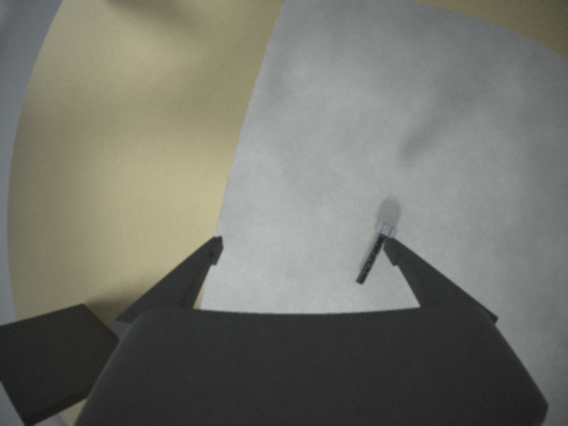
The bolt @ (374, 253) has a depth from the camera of 207 millimetres.
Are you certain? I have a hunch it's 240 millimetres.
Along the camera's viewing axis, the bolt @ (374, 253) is 207 millimetres out.
